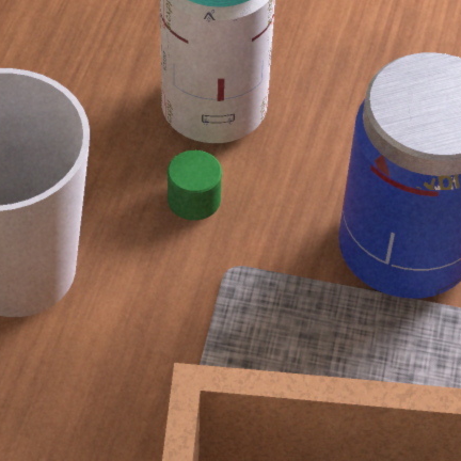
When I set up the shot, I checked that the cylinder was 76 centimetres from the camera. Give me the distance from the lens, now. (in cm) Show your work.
Distance from the camera = 76.0 cm (from the question)
Answer: 76.0 cm
